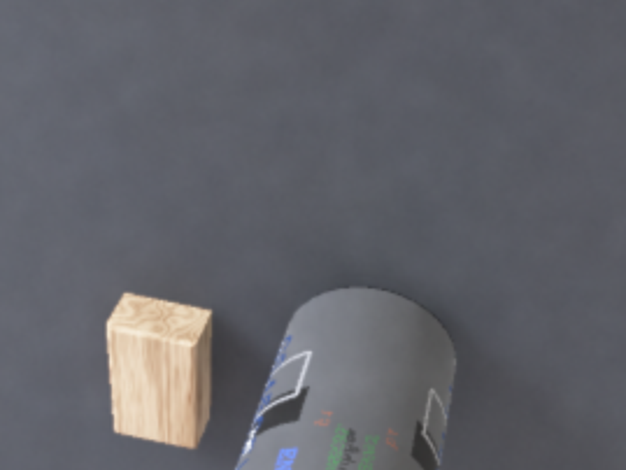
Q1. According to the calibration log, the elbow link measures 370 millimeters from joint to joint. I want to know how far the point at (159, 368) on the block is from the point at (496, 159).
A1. Approx. 155 millimeters

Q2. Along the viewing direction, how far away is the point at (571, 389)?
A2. Approx. 359 millimeters

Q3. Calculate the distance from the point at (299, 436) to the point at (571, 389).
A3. Approx. 124 millimeters

